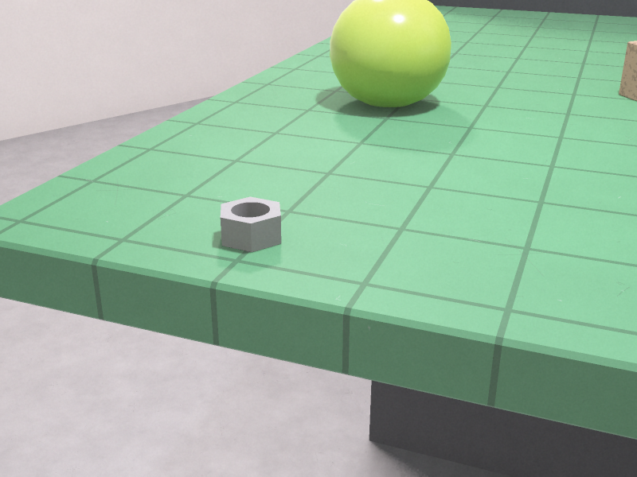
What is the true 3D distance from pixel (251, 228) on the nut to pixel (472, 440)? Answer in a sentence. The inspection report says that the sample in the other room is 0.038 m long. A straight line from pixel (251, 228) on the nut to pixel (472, 440) would be 0.973 m long.
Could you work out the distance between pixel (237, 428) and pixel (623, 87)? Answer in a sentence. The direct distance between pixel (237, 428) and pixel (623, 87) works out to 0.932 m.
